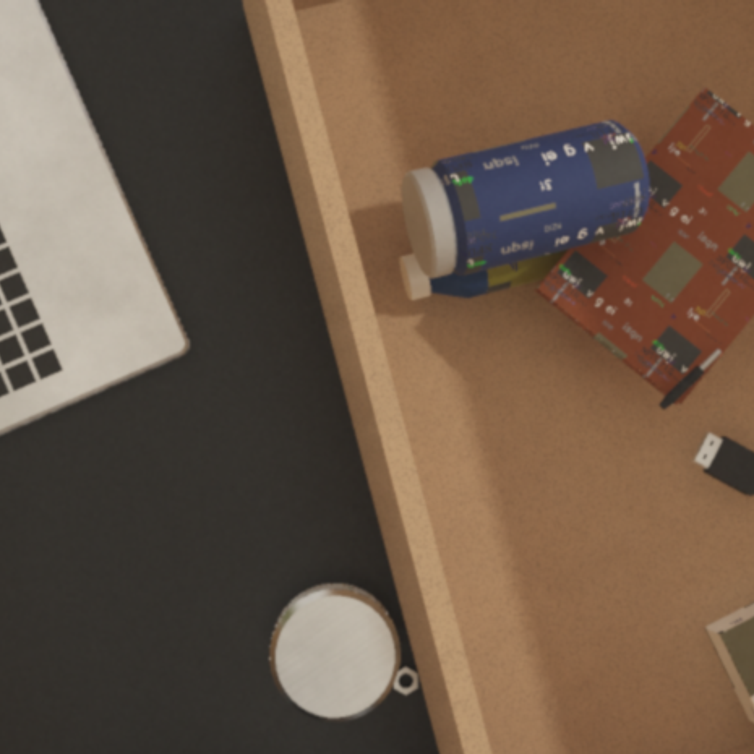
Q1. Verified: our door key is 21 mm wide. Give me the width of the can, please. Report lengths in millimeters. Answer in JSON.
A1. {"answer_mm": 84}

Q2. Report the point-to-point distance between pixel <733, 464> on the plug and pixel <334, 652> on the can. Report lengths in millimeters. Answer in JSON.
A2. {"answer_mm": 303}

